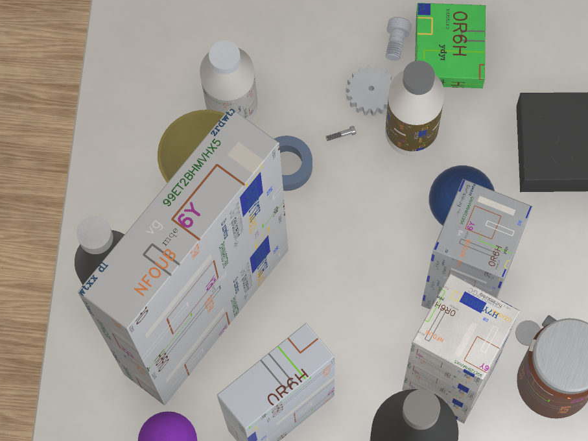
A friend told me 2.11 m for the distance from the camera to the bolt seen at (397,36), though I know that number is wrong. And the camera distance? Around 1.78 m
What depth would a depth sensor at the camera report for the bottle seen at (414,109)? Around 1.65 m
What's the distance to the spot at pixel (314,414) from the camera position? Around 1.69 m
